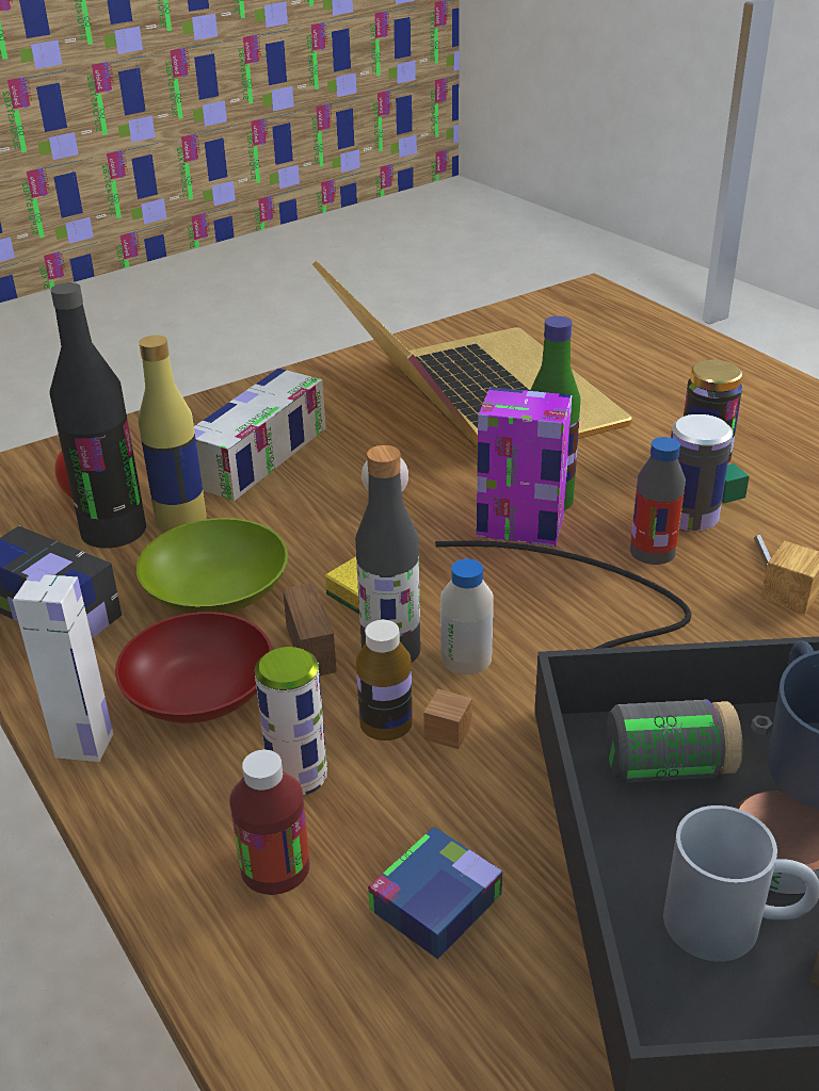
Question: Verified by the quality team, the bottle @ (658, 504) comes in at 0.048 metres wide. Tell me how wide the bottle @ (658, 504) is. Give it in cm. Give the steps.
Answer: True size ≈ 4.8 cm (given)
Answer: 4.8 cm
